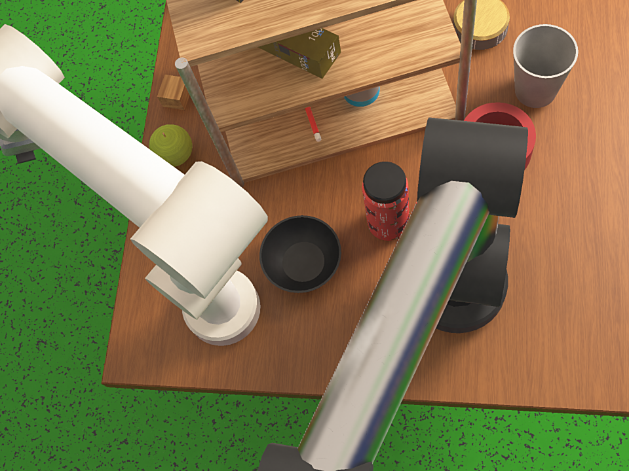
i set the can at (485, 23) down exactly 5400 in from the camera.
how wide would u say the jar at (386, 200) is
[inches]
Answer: Somewhere near 2.3 in.
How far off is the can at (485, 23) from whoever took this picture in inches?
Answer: It looks closer to 49.9 in, so I'd double-check that 5400 in.
